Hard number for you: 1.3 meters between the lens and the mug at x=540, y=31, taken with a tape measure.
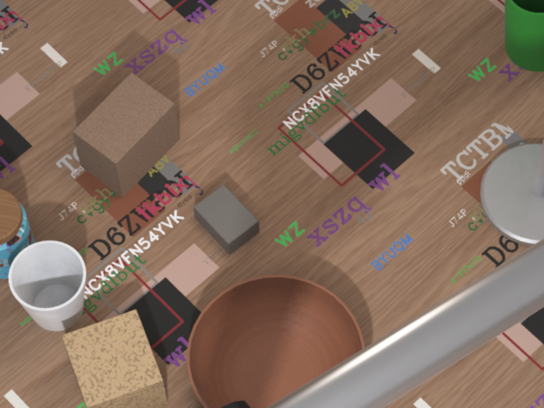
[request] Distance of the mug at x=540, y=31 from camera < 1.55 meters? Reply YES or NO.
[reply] YES
